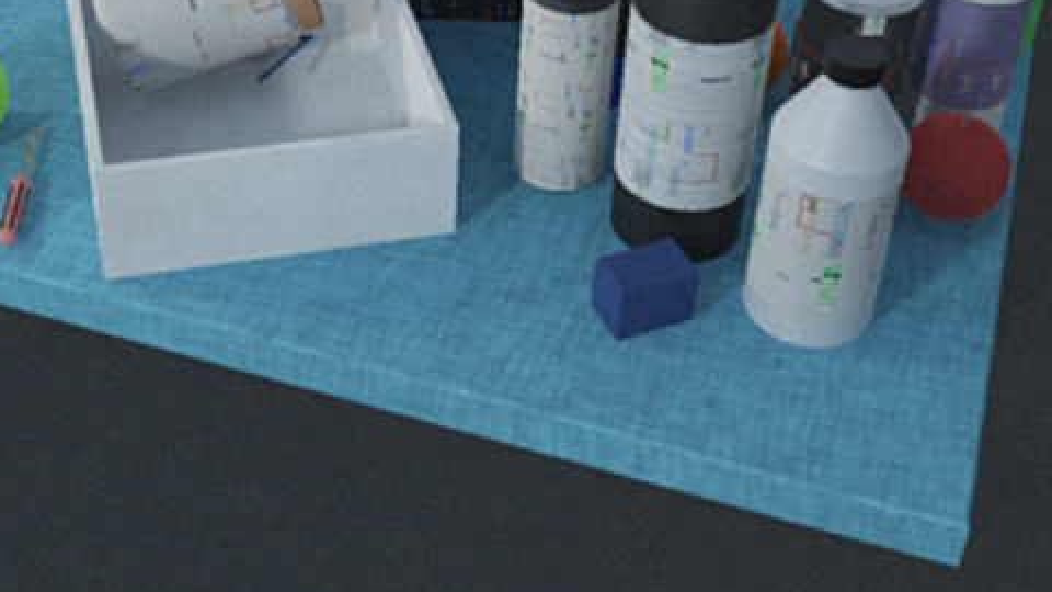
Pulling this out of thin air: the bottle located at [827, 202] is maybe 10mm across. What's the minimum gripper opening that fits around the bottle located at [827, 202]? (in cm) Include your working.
Depth ~ 91.5 cm
Endpoints: (762, 178), (894, 201)
Apparent size = sqrt((894 - 762)**2 + (201 - 178)**2) = 134 px
Focal length ~ 1780 px
Real size = depth * apparent size / focal length = 91.5 * 134 / 1780 = 6.9 cm
